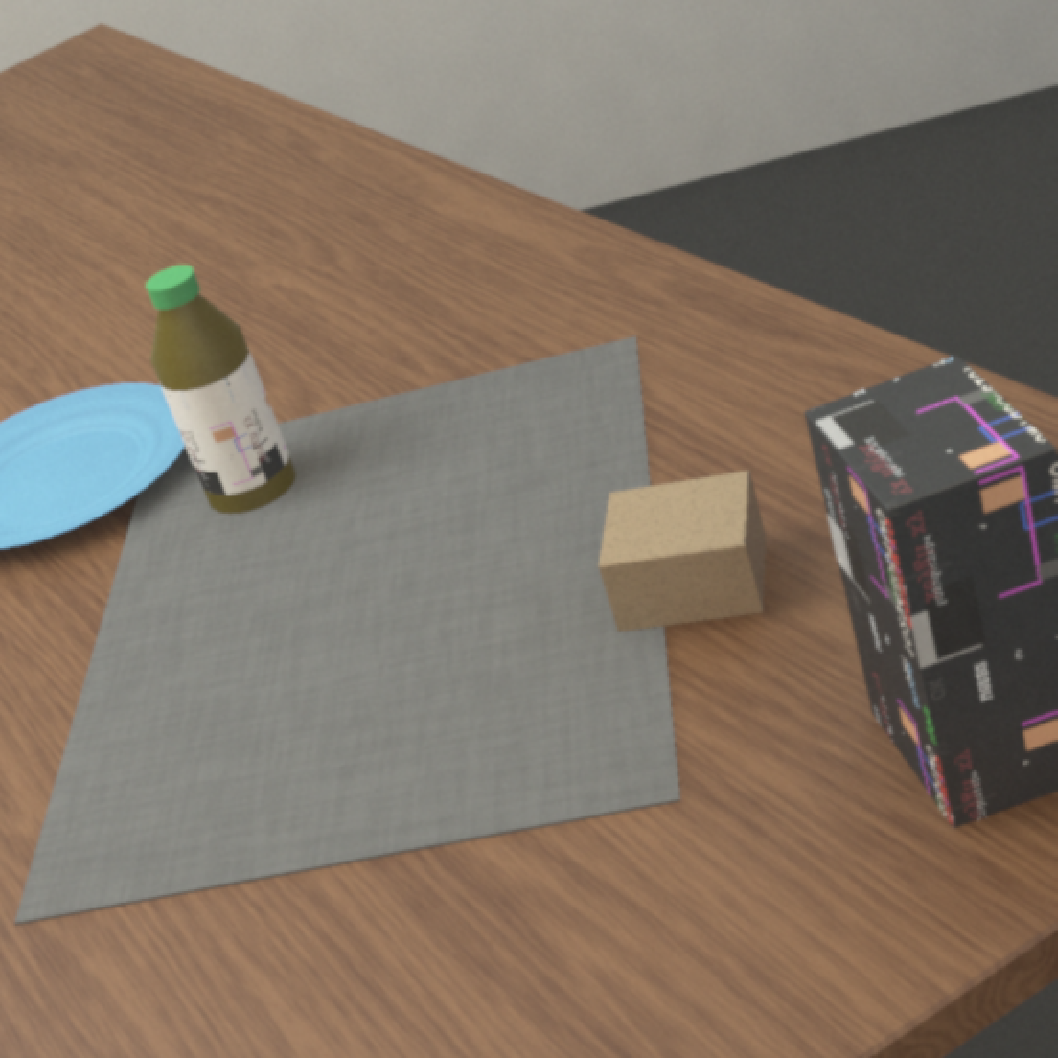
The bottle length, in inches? close to 6.2 in
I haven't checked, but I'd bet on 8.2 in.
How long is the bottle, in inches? I'd put the bottle at 6.2 in.
